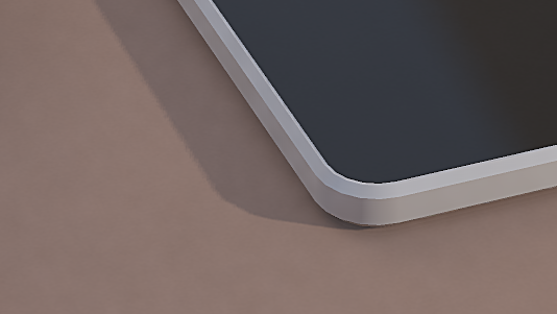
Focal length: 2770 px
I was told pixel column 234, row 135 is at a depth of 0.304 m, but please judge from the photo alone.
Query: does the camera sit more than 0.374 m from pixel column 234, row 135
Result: Yes.
